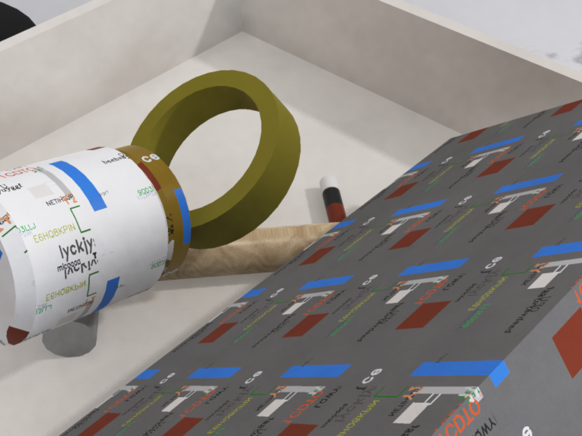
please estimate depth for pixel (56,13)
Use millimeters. 764
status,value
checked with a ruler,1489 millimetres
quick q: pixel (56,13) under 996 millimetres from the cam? no
